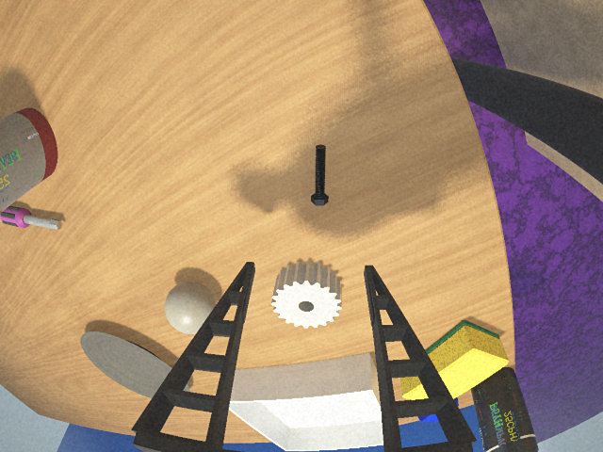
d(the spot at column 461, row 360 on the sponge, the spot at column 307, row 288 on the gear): 15.1cm.
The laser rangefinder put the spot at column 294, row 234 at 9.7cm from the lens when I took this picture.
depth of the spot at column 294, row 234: 9.7cm.
